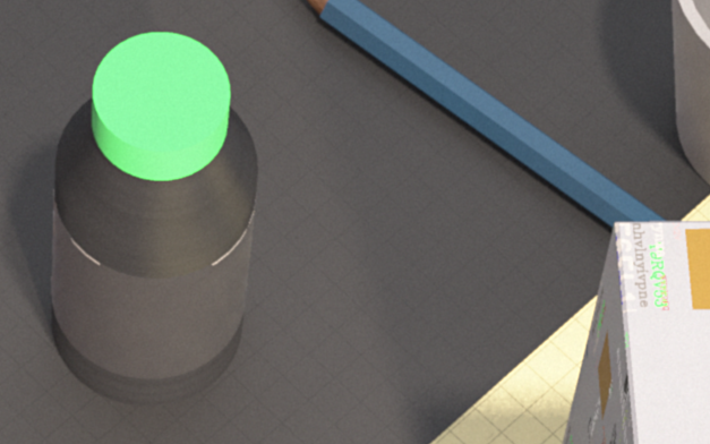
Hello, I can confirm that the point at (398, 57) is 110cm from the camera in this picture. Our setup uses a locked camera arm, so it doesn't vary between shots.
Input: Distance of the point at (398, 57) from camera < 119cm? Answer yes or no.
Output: yes
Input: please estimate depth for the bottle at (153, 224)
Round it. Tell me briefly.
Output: The depth is 100cm.
